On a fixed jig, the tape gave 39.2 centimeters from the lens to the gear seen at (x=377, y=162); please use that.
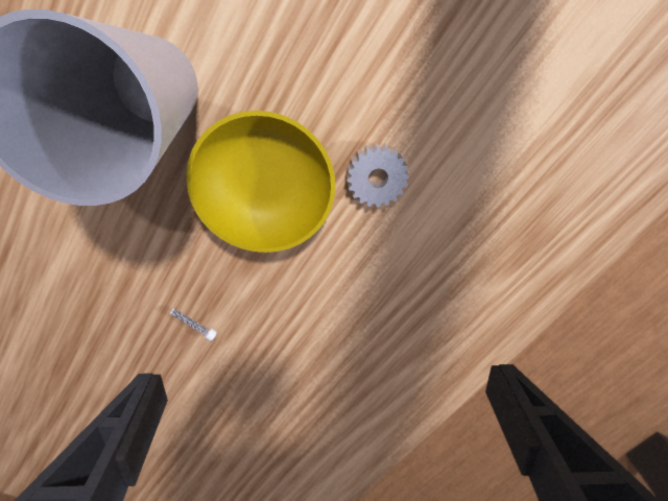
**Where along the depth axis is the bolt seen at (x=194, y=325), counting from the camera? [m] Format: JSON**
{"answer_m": 0.48}

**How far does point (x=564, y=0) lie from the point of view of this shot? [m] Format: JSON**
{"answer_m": 0.353}

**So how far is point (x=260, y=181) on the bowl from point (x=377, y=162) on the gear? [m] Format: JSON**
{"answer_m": 0.111}

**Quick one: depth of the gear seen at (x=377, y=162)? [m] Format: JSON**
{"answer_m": 0.392}

